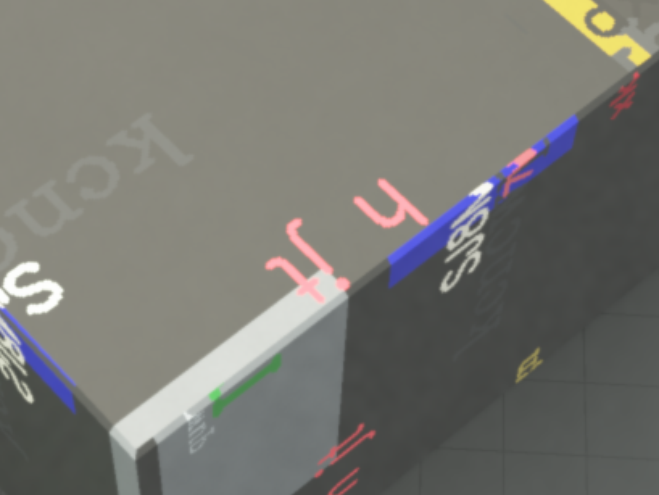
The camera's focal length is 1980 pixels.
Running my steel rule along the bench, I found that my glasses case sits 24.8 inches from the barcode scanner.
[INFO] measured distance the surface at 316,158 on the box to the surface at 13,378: 1.9 inches.
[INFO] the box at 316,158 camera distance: 10.1 inches.
